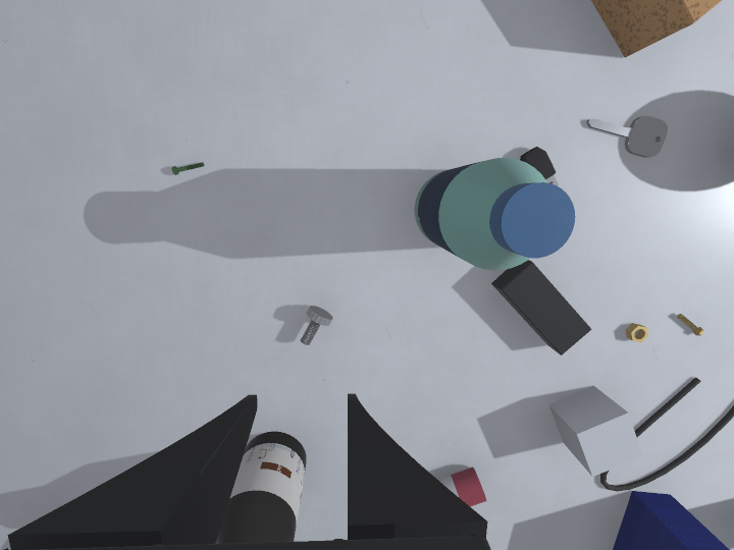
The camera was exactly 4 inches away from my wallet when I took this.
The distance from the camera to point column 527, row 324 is 12 inches.
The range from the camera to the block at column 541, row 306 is 11 inches.
